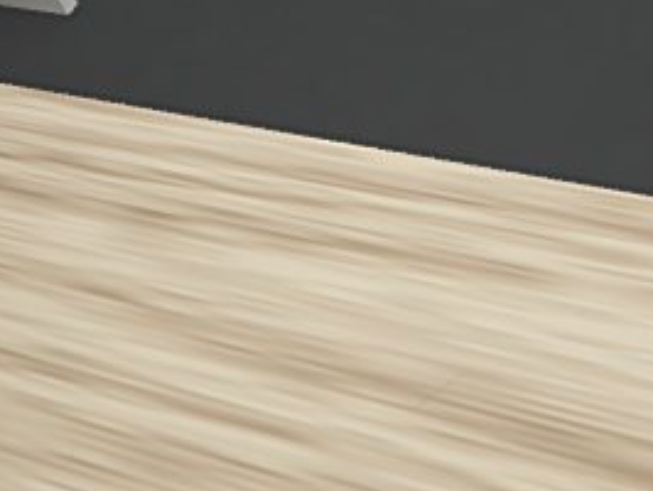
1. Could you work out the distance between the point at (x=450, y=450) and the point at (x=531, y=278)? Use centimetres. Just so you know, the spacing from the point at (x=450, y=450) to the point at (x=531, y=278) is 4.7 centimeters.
4.7 centimeters.
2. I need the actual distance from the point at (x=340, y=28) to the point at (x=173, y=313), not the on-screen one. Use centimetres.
~116.6 centimeters.
